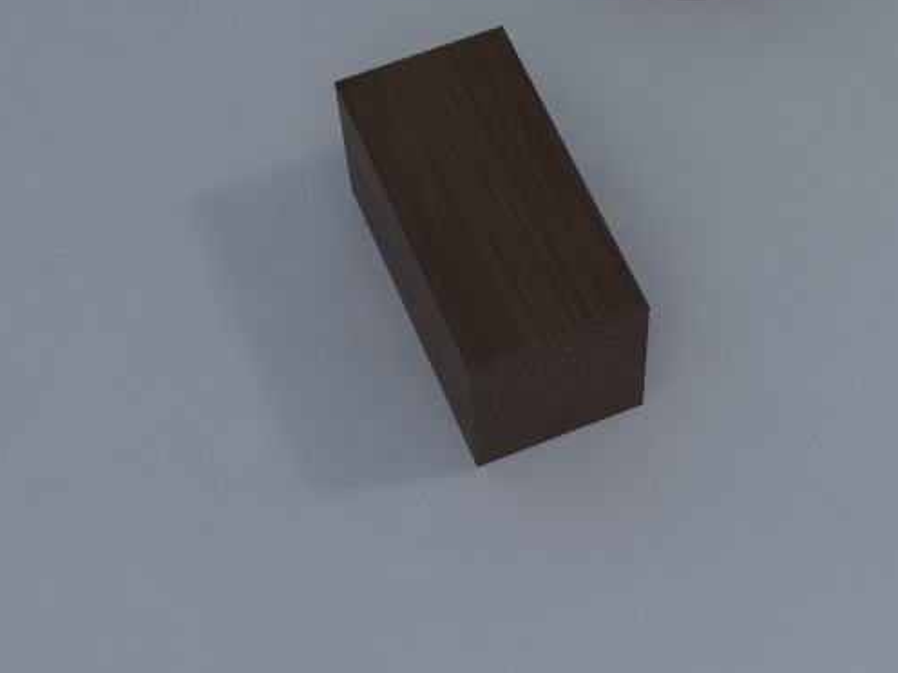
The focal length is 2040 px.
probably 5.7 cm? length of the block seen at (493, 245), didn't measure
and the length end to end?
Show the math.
Depth ≈ 55.6 cm
Edges: (412, 55), (580, 426)
Span in pixels = √((580 − 412)² + (426 − 55)²) = 407 px
Actual span = depth × span in pixels / focal length = 55.6 × 407 / 2040 = 11.1 cm
